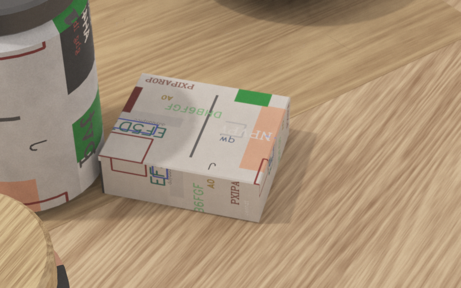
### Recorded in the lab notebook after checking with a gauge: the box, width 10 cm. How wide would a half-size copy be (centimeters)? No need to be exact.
5 cm

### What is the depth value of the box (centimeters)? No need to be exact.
60 cm

